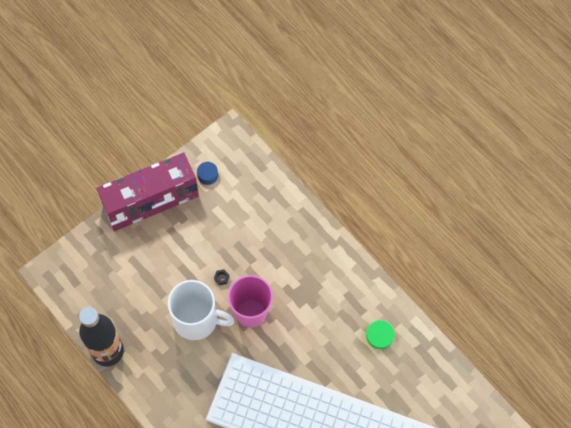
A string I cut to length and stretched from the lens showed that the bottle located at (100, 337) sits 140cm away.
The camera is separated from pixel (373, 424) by 147cm.
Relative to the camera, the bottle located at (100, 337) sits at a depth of 140cm.
